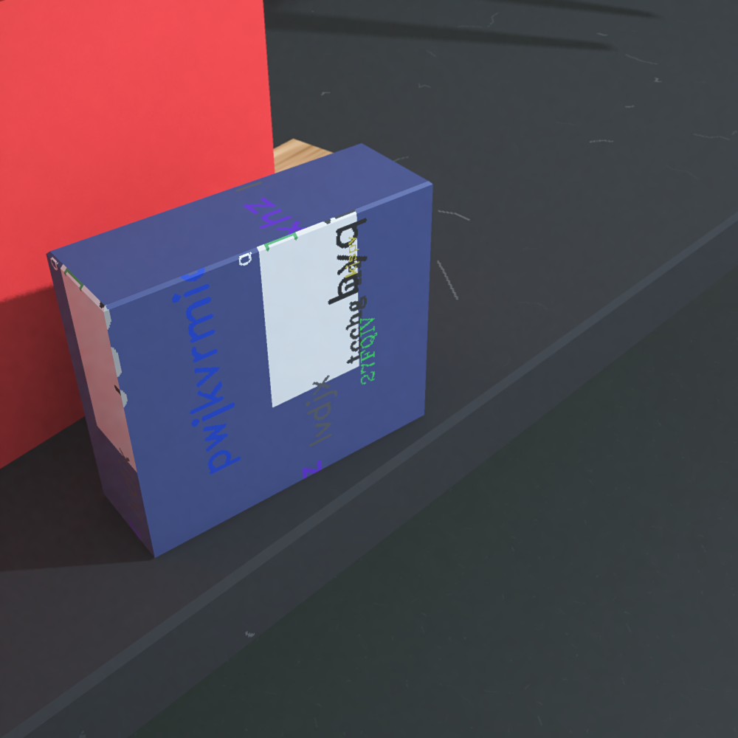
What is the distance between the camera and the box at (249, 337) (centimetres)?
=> 23.6
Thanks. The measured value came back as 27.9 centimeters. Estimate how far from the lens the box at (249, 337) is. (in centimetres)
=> 27.9
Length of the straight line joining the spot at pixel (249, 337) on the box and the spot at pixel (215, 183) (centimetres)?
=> 10
